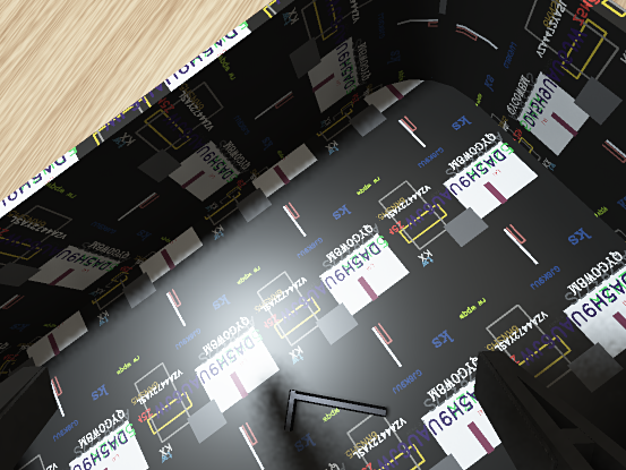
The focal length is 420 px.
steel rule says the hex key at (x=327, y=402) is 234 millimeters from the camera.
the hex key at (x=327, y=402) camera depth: 234 millimeters
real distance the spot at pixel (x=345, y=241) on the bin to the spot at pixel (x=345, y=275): 21 millimeters
